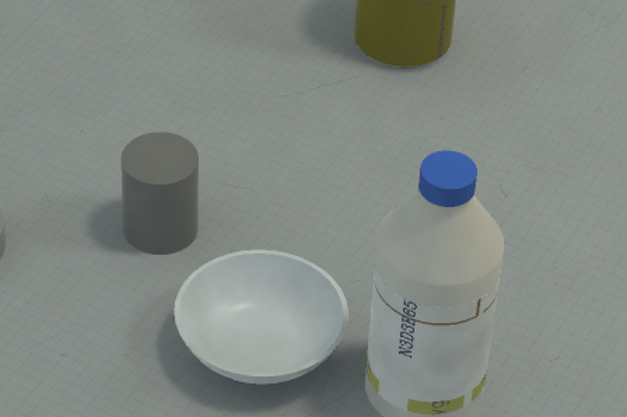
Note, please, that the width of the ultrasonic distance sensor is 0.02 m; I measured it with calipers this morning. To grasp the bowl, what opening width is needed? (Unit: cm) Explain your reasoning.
Distance ≈ 131.2 cm
Opposite edges: (175, 316), (347, 316)
Apparent size = 347 - 175 = 172 px
Focal length ≈ 2250 px
Physical size = distance * apparent size / focal length = 131.2 * 172 / 2250 = 10.0 cm
